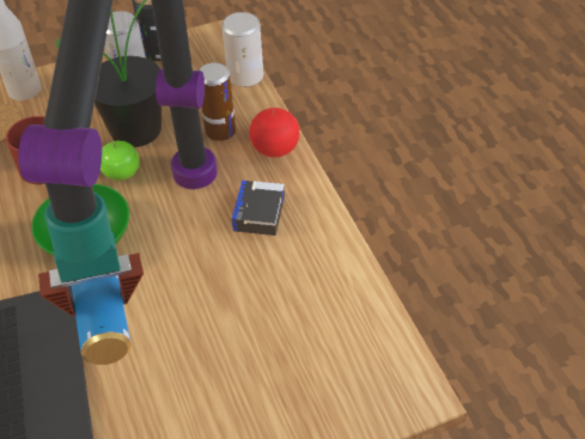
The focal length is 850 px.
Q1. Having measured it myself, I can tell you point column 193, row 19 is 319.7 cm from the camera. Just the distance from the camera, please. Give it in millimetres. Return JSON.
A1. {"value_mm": 3197}

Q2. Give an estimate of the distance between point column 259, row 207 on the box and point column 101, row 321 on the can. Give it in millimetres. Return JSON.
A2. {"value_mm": 439}

